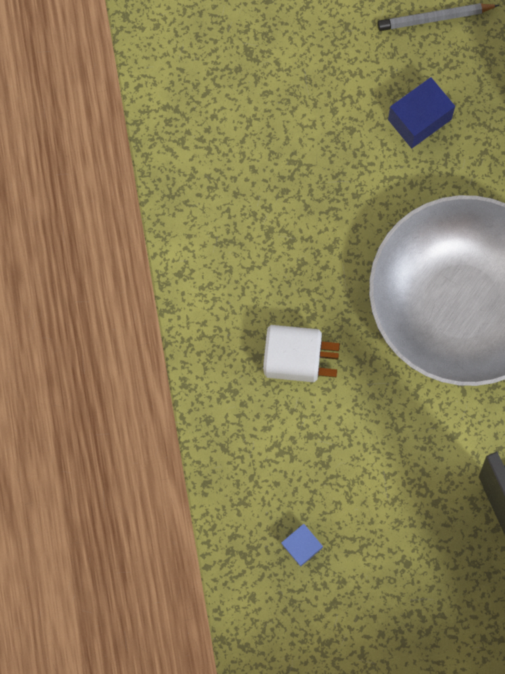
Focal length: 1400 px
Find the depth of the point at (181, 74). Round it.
122 centimetres
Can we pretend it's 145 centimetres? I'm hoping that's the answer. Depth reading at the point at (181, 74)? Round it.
122 centimetres
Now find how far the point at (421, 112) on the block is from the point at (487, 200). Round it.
10 centimetres
